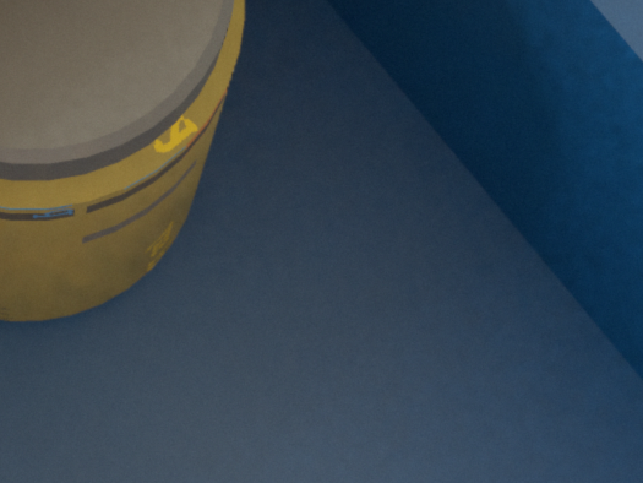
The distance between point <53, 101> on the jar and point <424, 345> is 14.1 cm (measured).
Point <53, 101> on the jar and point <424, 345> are 14.1 cm apart.
